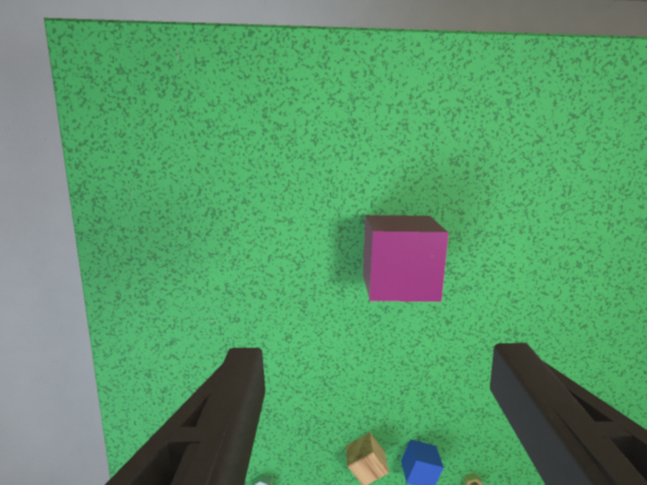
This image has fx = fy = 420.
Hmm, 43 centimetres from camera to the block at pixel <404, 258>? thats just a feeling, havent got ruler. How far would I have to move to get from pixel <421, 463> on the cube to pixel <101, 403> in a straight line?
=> 25.4 centimetres.
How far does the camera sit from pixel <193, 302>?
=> 30.7 centimetres.
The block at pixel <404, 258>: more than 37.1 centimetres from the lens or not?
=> No.
